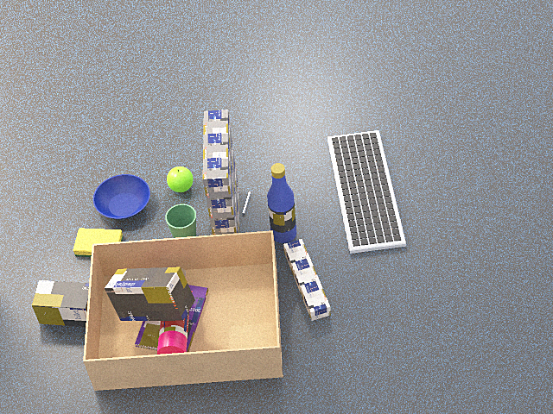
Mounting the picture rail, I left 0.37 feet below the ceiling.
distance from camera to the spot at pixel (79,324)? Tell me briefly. 7.8 feet or so.
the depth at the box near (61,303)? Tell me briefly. Approximately 7.6 feet.
